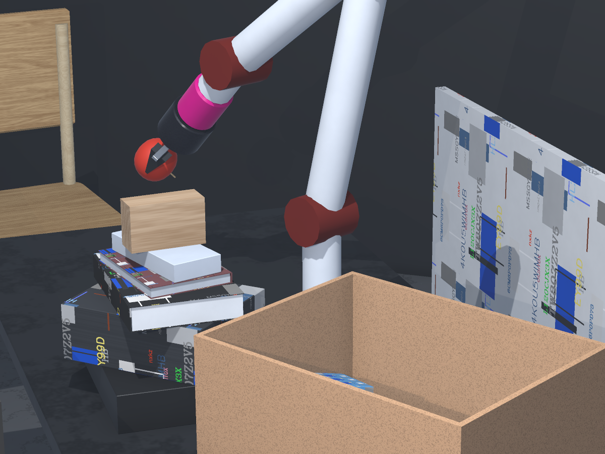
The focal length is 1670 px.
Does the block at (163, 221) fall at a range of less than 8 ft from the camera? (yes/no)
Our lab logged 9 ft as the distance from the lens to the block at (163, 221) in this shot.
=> no
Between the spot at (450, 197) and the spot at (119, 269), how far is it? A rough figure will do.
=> Straight line: 4 ft.
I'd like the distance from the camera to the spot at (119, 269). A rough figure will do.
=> The depth is 9 ft.
